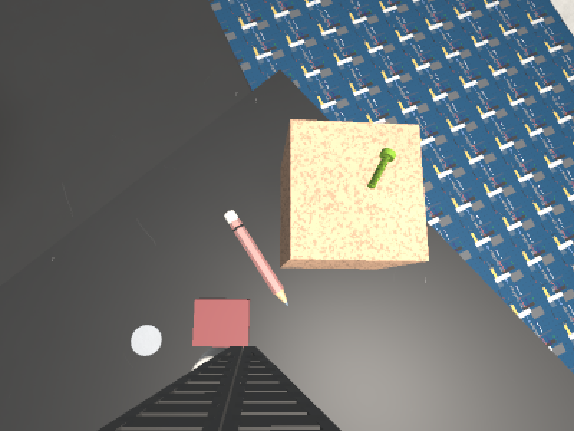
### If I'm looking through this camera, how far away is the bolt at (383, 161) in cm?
19.5 cm

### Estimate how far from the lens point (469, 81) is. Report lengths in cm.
138.1 cm

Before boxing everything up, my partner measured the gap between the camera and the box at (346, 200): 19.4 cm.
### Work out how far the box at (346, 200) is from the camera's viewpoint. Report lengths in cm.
19.4 cm

